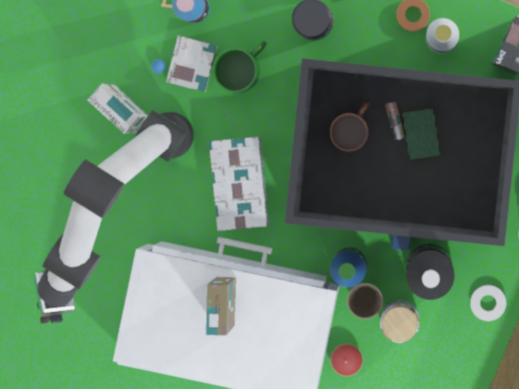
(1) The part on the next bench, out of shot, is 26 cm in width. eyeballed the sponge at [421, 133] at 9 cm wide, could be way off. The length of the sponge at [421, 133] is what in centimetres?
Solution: 9 cm
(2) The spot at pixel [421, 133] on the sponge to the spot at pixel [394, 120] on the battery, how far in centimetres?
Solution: 6 cm
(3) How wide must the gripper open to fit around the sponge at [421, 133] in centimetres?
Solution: 6 cm
